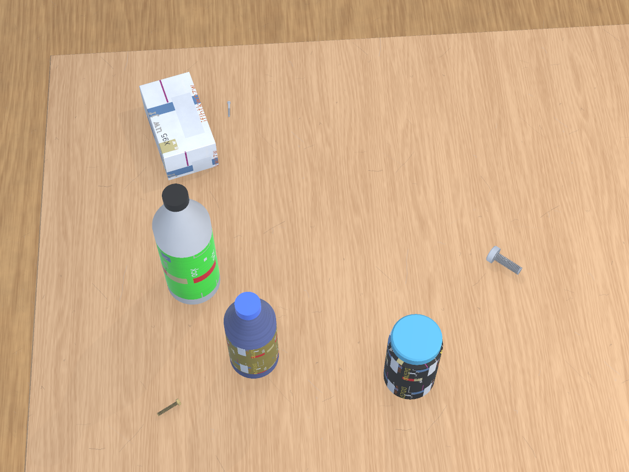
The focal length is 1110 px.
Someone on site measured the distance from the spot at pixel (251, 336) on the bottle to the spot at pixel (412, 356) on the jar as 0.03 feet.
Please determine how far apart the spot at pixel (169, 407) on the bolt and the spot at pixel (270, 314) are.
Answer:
Approx. 0.6 feet.
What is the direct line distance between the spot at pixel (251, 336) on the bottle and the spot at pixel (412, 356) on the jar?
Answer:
It looks closer to 0.6 feet, so I'd double-check that 0.03 feet.
